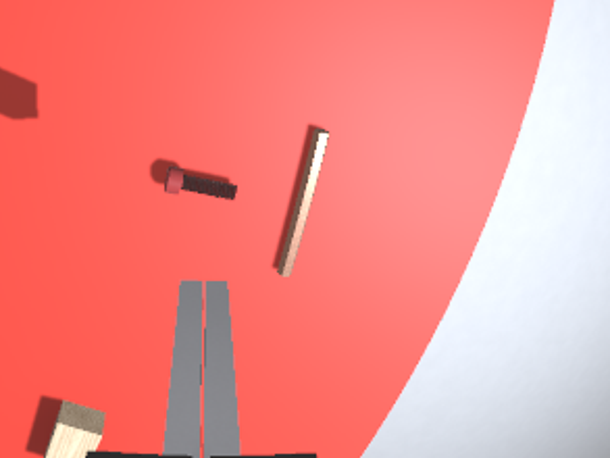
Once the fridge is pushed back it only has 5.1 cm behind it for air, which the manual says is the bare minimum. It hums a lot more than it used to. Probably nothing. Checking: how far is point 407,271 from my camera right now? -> 27.4 cm
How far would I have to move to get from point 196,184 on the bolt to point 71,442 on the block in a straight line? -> 18.8 cm
